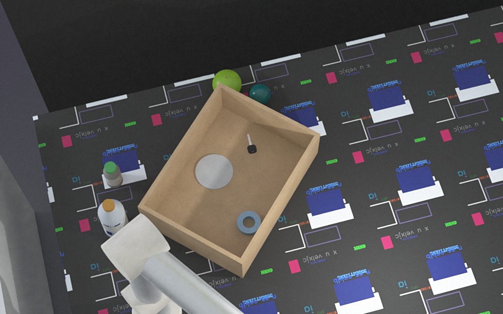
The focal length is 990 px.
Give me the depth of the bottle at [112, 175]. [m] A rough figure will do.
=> 2.5 m
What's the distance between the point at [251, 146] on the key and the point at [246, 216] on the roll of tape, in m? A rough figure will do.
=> 0.2 m
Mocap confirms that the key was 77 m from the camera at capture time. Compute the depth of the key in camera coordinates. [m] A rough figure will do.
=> I think there's been a mix-up: it looks like 2.6 m, not 77 m.
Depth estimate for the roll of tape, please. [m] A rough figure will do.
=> 2.5 m
